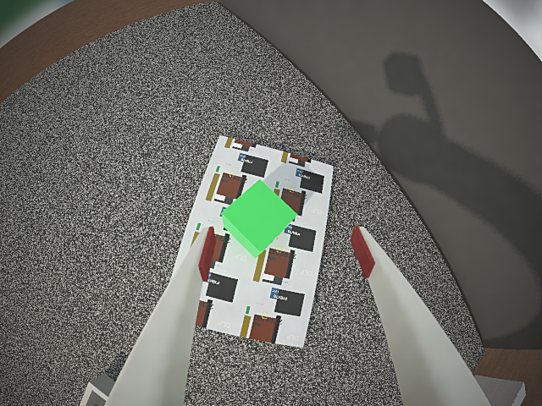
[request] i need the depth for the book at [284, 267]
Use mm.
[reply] The book at [284, 267] sits about 253 mm away.
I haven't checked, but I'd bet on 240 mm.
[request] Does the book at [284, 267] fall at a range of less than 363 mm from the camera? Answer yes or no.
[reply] Yes.
